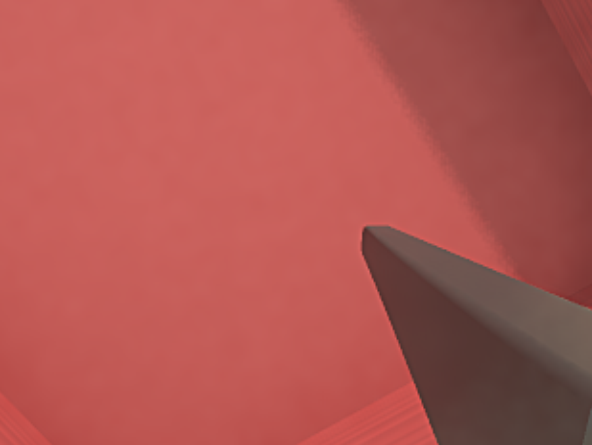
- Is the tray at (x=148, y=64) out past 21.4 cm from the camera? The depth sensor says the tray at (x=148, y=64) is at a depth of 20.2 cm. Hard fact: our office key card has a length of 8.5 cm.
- No.
